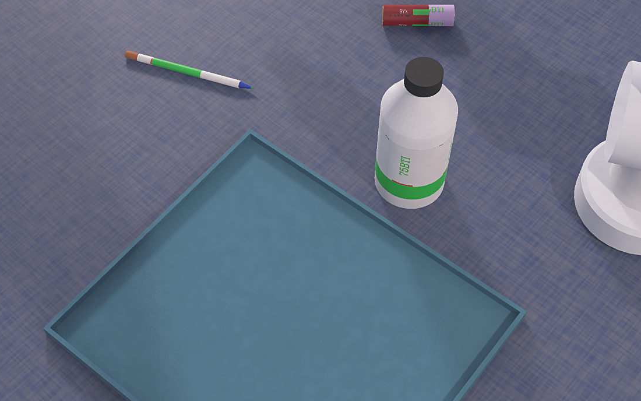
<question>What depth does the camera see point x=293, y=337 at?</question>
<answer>80.5 centimeters</answer>
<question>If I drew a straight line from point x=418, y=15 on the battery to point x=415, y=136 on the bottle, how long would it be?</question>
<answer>22.9 centimeters</answer>
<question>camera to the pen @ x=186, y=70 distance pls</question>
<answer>95.1 centimeters</answer>
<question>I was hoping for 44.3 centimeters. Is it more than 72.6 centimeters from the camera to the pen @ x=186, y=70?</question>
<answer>yes</answer>
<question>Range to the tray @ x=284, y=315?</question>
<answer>81.6 centimeters</answer>
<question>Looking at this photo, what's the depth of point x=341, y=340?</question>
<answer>80.3 centimeters</answer>
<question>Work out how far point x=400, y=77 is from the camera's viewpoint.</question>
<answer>95.5 centimeters</answer>
